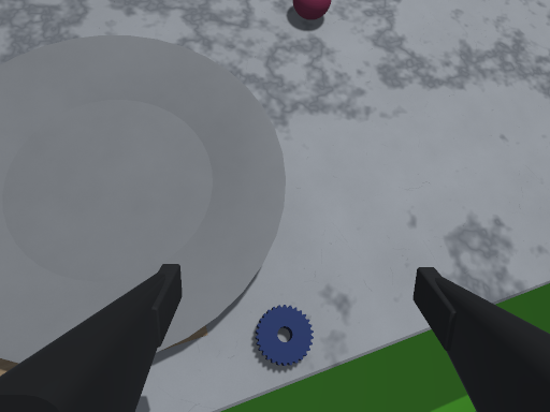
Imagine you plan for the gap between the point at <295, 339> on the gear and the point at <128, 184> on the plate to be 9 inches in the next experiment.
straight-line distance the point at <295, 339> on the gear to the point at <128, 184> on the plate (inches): 7
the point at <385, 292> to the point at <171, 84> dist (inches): 9
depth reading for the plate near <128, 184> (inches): 11
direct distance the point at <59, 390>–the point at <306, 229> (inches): 9
